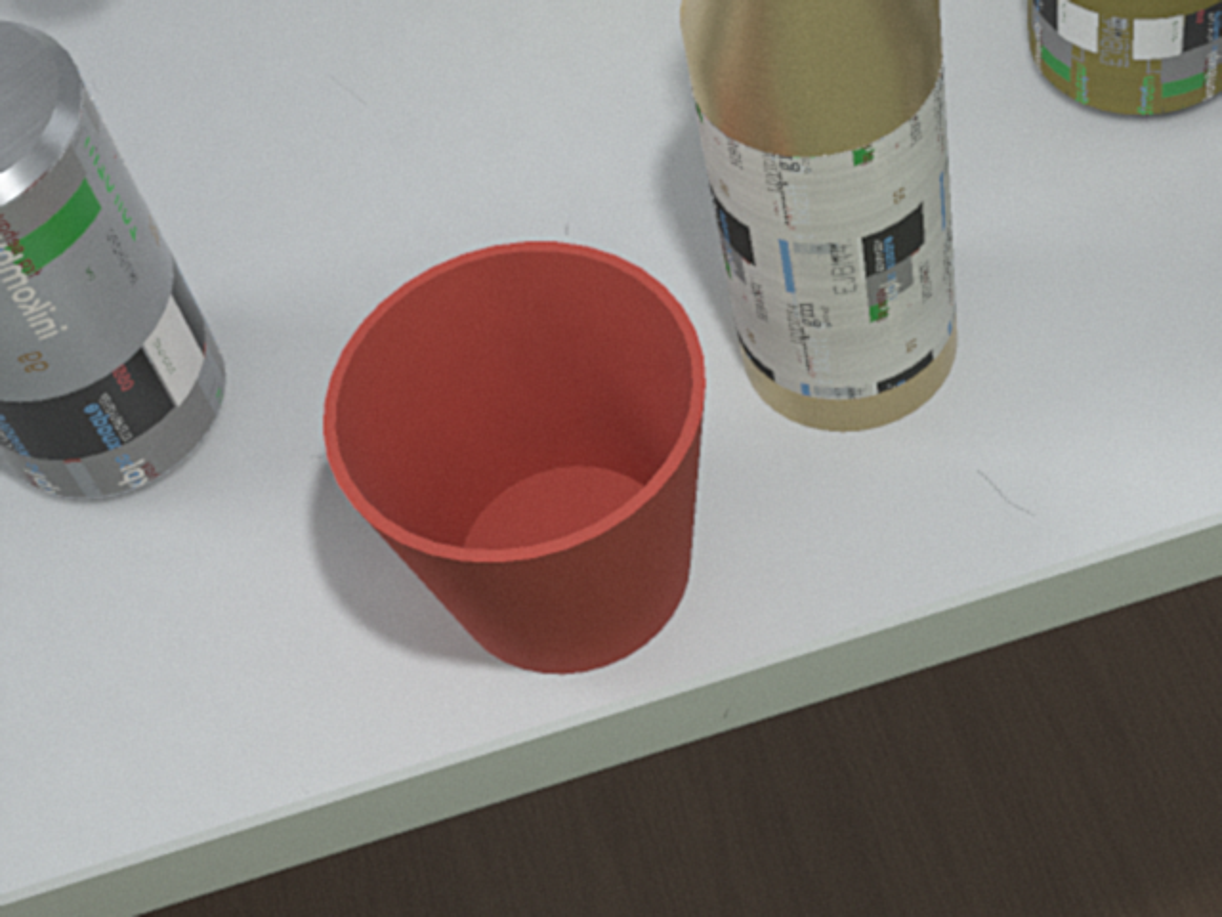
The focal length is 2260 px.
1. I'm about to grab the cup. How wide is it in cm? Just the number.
9
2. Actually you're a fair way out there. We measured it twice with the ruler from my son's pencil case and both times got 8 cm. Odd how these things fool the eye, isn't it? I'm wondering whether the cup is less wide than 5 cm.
No
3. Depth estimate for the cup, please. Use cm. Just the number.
54
